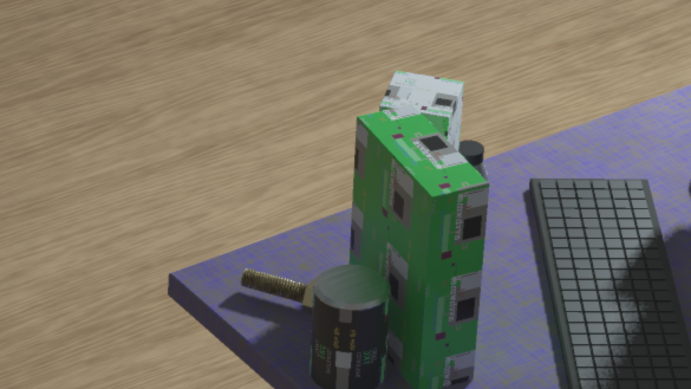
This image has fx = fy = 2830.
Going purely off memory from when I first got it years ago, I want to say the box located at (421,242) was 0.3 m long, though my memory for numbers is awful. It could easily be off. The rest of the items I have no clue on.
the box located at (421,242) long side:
0.26 m
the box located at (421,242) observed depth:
2.67 m
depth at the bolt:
2.85 m
